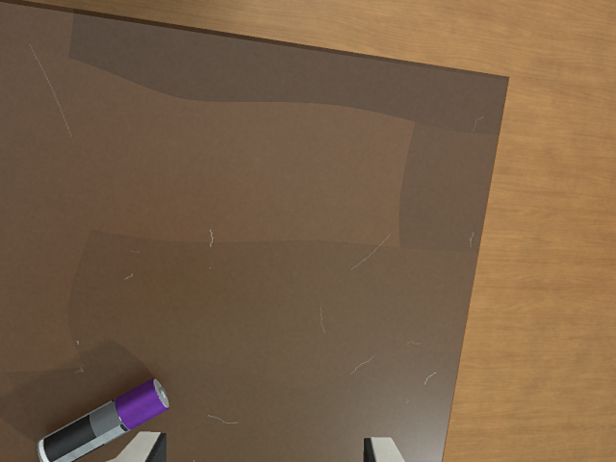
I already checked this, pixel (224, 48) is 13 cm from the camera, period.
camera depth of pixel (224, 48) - 13 cm
